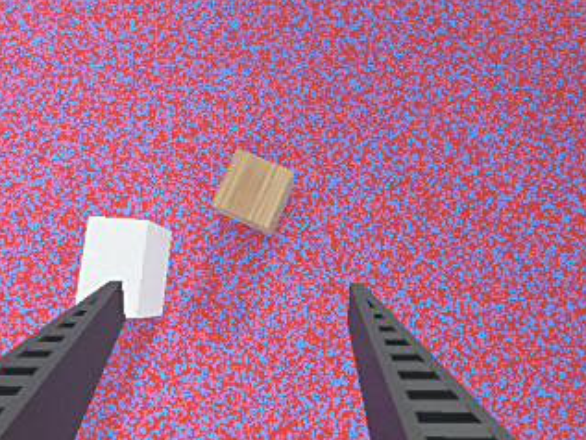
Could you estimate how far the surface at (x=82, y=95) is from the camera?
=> 29.3 cm
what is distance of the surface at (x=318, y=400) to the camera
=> 26.6 cm
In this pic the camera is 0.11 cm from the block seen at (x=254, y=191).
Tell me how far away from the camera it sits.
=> I think there's been a mix-up: it looks like 25.1 cm, not 0.11 cm.
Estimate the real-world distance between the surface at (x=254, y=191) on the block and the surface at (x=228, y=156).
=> 4.5 cm
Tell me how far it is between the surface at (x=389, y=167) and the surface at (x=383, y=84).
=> 5 cm
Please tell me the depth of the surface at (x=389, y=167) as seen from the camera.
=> 28.3 cm
